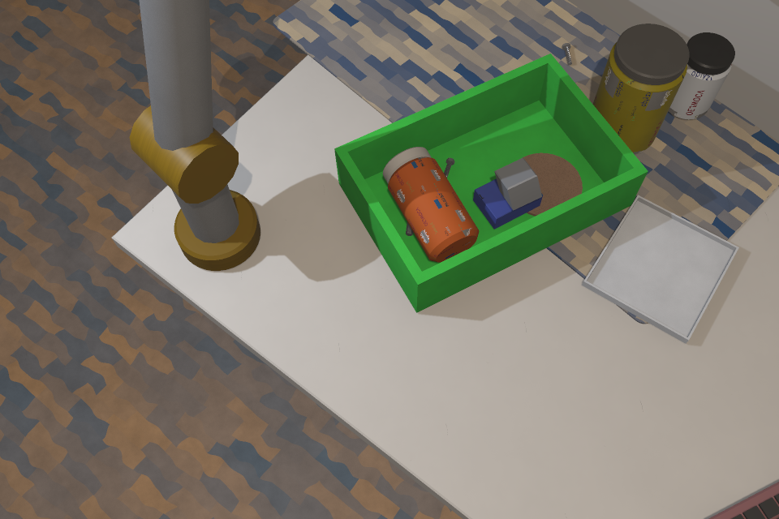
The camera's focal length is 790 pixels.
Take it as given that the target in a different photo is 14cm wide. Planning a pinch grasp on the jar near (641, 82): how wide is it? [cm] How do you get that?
Distance from the camera ≈ 90.4 cm
Endpoints: (605, 68), (672, 100)
Apparent size = sqrt((672 - 605)^2 + (100 - 68)^2) = 74 px
Real size = distance from the camera * apparent size / focal length = 90.4 * 74 / 790 = 8.5 cm
